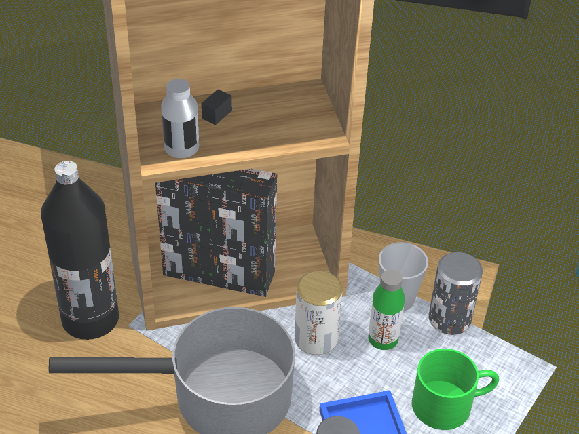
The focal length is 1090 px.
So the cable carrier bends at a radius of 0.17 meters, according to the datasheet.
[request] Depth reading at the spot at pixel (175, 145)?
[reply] 1.44 meters
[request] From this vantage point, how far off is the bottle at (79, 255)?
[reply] 1.51 meters
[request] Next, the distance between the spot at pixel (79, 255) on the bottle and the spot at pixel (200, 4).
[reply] 0.38 meters
